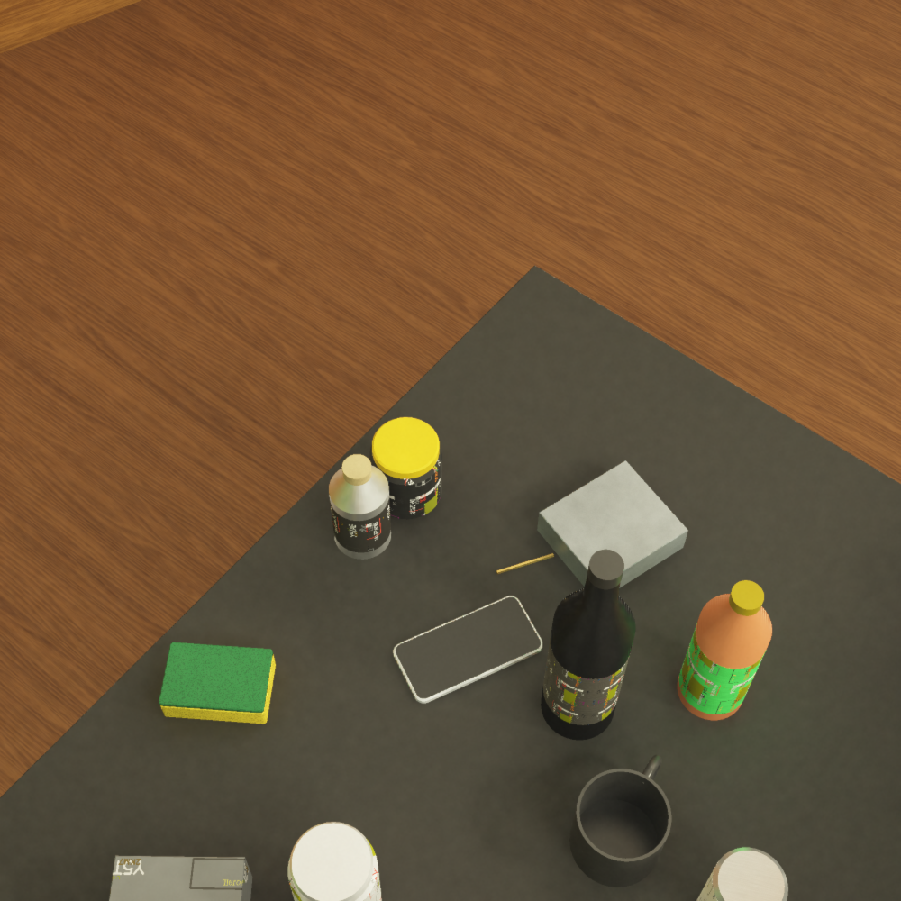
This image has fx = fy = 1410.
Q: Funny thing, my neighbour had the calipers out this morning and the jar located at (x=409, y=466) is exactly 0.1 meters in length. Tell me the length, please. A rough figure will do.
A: 0.1 meters.
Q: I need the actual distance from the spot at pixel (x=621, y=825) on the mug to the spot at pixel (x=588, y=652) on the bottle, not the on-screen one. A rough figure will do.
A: 0.2 meters.
